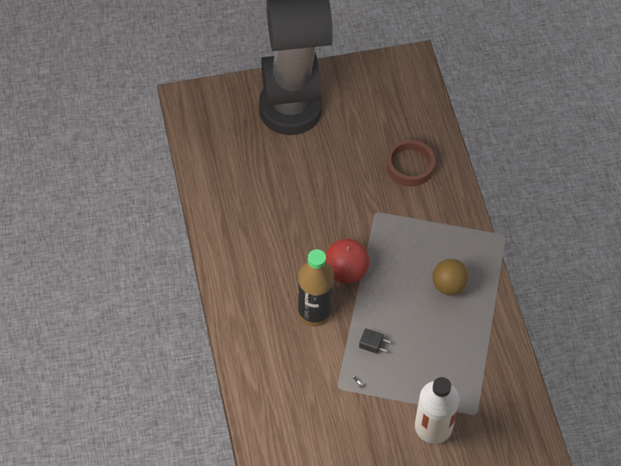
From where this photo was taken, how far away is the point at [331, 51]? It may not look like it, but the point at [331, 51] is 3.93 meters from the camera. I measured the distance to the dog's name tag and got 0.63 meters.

3.93 meters

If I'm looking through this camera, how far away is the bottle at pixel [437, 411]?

2.47 meters

